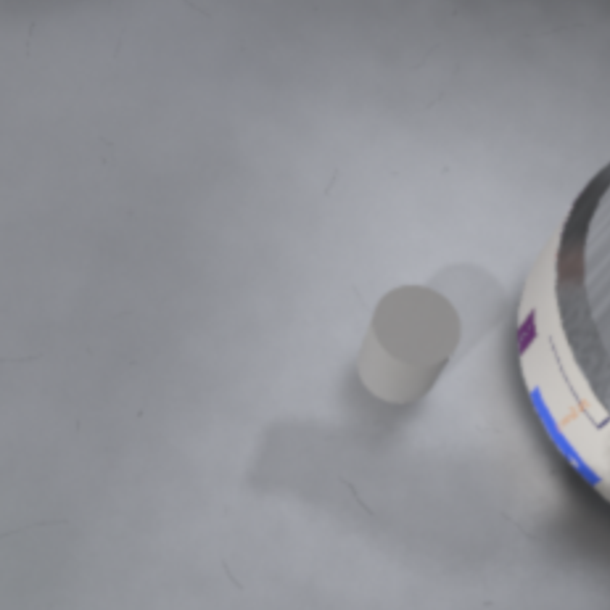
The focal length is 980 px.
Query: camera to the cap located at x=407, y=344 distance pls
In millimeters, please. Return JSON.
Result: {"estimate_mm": 200}
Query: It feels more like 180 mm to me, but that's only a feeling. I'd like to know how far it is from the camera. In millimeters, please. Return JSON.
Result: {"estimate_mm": 200}
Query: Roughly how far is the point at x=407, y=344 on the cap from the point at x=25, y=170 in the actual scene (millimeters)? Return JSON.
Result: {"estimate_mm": 103}
